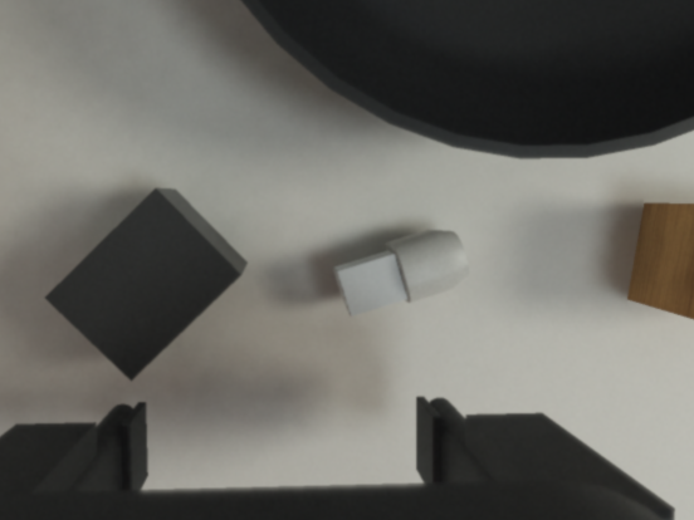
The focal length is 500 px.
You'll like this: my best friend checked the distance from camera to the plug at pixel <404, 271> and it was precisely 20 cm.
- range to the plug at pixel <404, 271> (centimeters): 20
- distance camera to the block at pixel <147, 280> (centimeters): 17.7
